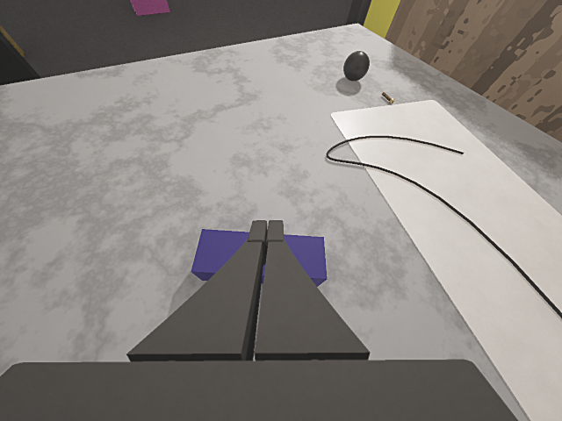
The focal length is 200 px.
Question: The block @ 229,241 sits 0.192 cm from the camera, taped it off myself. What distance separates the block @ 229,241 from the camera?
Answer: I think there's been a mix-up: it looks like 0.192m, not 0.192 cm.

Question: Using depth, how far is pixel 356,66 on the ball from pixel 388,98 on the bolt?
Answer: 0.089m

